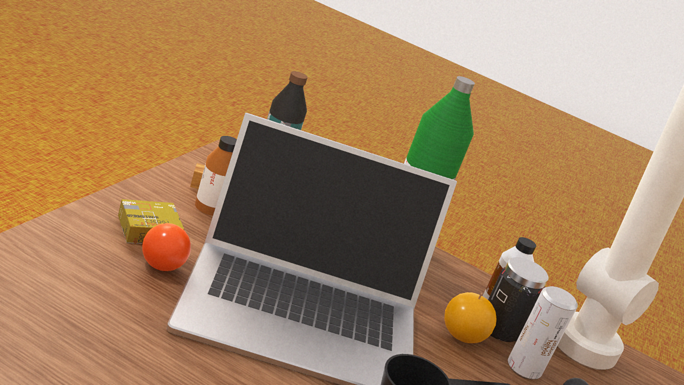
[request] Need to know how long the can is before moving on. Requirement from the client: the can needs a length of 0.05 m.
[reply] approximately 0.14 m
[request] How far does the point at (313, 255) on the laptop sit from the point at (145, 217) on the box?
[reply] approximately 0.25 m
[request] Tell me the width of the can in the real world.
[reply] approximately 0.05 m
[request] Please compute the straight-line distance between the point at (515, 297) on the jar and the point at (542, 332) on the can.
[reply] approximately 0.08 m
